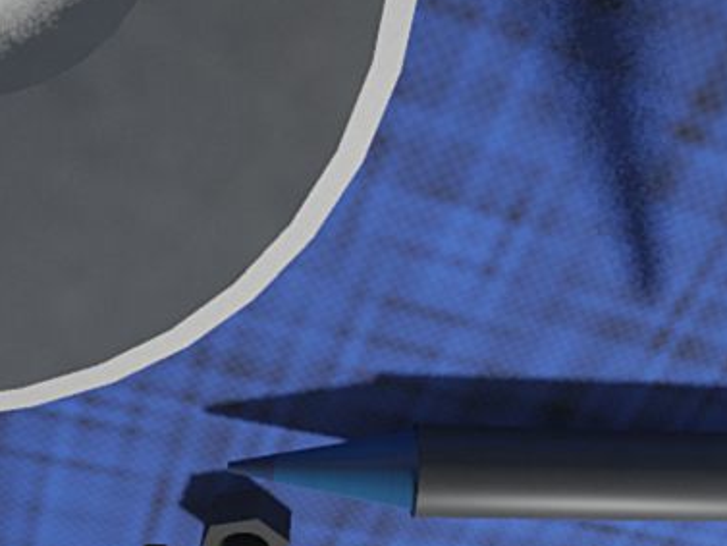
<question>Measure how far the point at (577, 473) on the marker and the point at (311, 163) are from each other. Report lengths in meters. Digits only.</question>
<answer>0.087</answer>
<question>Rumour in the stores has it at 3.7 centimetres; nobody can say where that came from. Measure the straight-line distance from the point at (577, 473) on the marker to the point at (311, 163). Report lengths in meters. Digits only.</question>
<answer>0.087</answer>
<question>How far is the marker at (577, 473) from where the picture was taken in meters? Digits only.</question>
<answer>0.152</answer>
